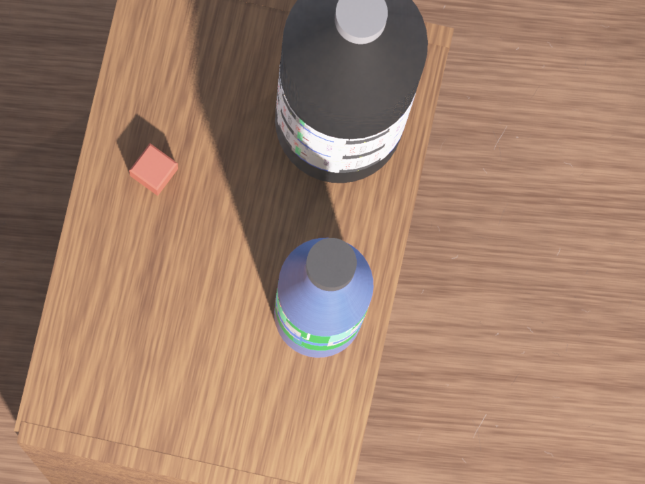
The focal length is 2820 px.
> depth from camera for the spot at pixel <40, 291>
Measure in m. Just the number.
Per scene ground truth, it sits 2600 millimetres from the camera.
2.6
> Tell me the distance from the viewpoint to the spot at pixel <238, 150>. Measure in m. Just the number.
2.17
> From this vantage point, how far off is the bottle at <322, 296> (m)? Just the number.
1.94
